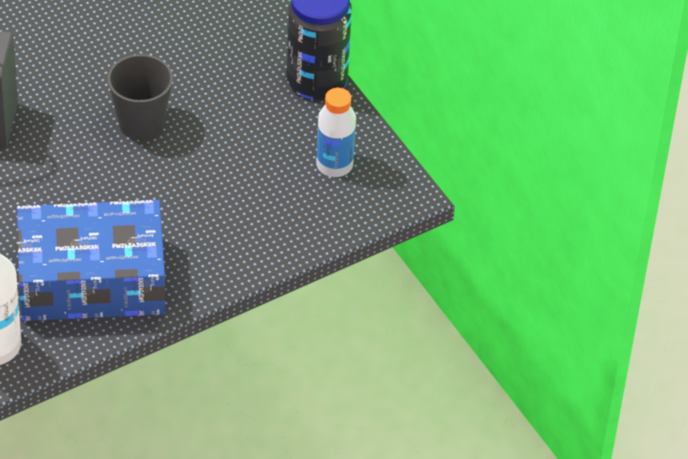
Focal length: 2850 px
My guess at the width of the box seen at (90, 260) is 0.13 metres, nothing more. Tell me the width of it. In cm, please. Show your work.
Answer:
Depth ~ 327.5 cm
Edges: (18, 263), (163, 257)
Size in pixels = sqrt((163 - 18)**2 + (263 - 257)**2) = 145 px
True size = depth * size in pixels / focal length = 327.5 * 145 / 2850 = 16.7 cm
